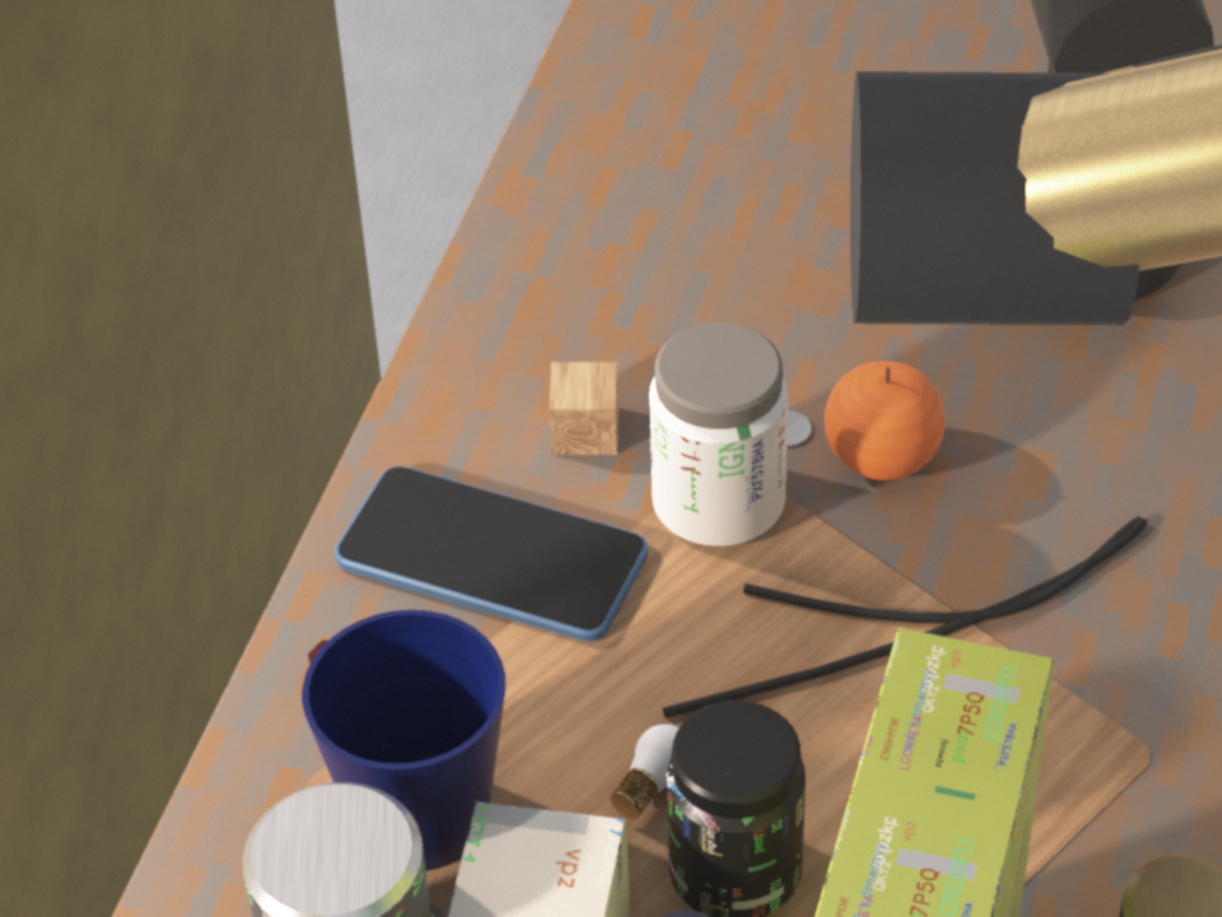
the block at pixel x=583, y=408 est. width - 0.1 ft.
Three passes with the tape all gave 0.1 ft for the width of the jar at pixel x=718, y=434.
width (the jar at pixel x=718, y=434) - 0.1 ft.
